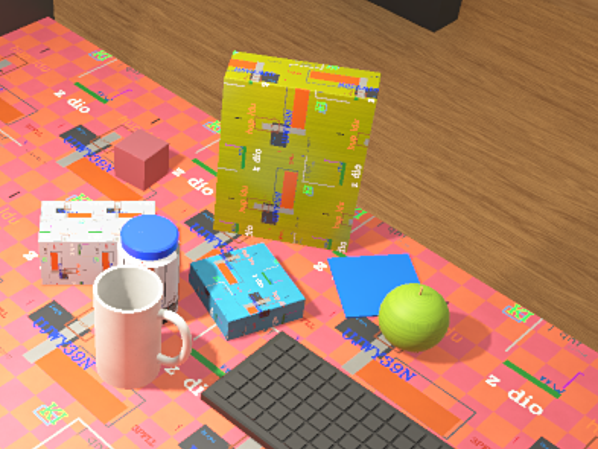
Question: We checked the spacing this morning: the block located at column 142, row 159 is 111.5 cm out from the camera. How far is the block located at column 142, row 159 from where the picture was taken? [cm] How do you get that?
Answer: Depth = 111.5 cm (from the question)
No estimate is needed, so the answer is 111.5 cm.
